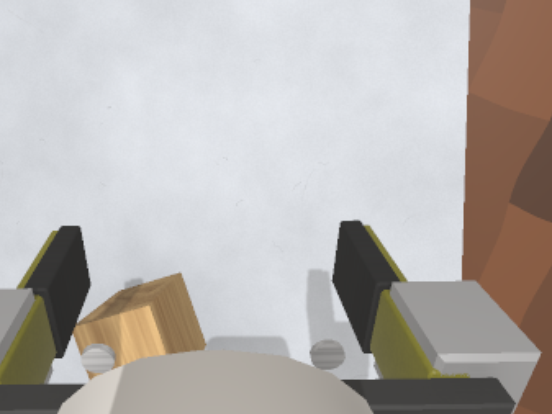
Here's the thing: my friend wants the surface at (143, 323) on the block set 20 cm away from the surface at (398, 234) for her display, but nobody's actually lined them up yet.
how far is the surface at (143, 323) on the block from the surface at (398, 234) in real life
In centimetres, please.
10.9 cm
